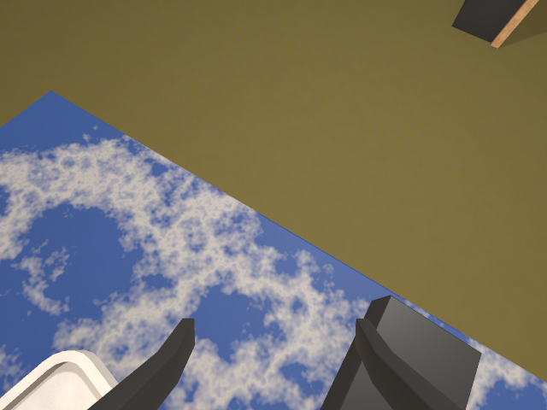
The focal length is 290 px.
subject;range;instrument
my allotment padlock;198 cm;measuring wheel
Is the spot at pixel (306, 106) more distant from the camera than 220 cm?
No.
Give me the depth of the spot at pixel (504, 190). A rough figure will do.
Roughly 114 cm.
